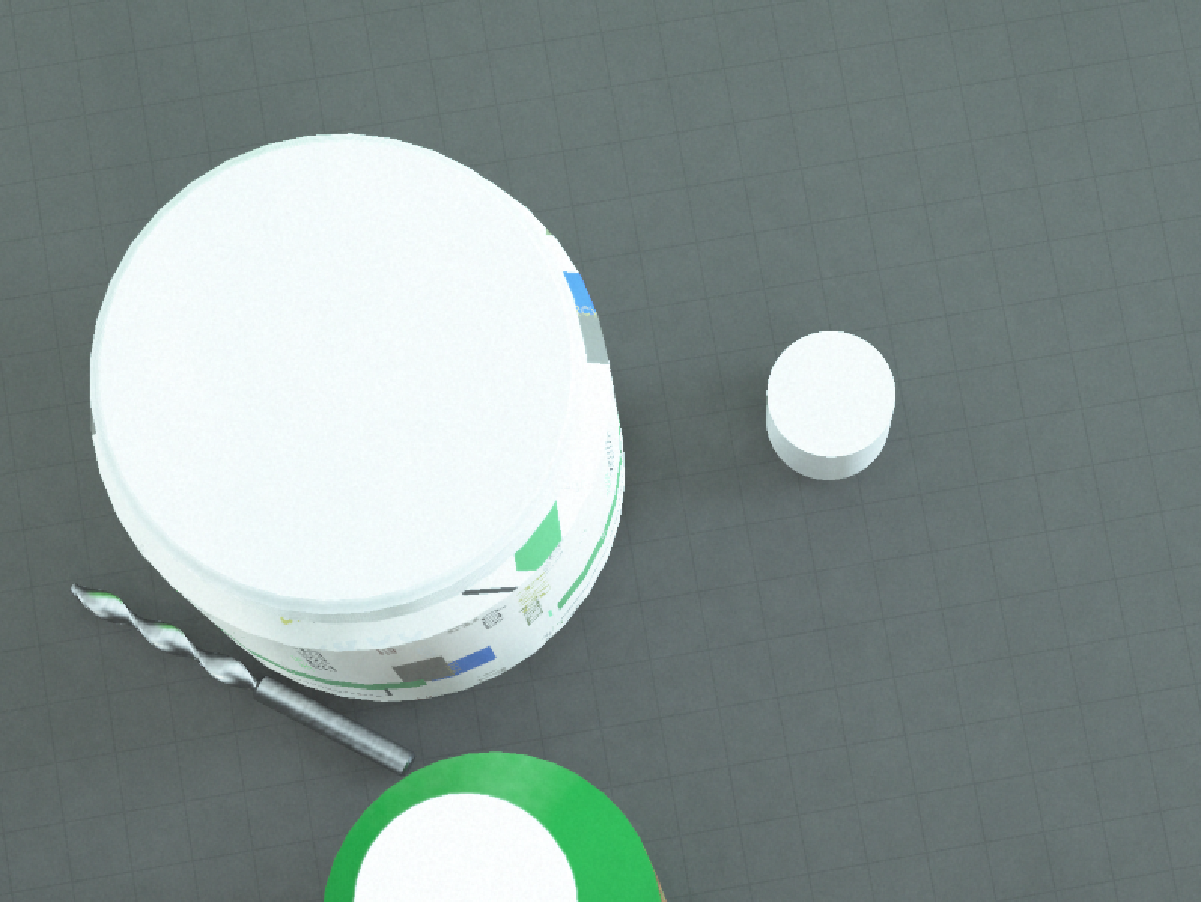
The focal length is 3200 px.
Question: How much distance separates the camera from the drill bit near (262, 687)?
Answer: 0.604 metres

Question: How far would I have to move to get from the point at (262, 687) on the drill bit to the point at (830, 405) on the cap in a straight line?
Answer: 0.12 metres

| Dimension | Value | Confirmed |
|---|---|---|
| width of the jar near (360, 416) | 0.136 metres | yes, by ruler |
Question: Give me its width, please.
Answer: 0.136 metres

